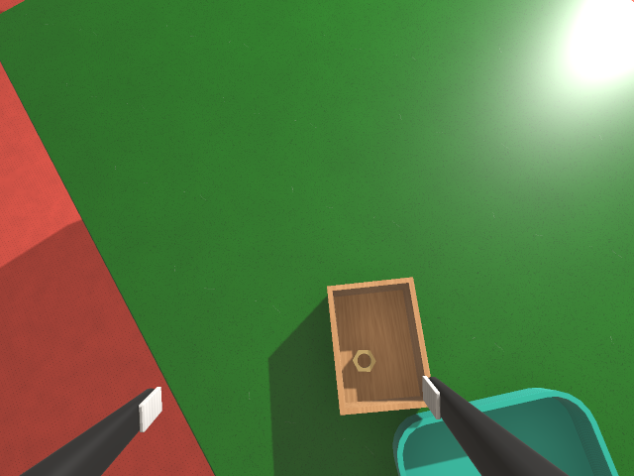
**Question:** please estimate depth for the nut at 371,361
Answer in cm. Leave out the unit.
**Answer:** 35

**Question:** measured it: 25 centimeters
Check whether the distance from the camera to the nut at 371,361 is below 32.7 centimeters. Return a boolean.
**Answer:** True

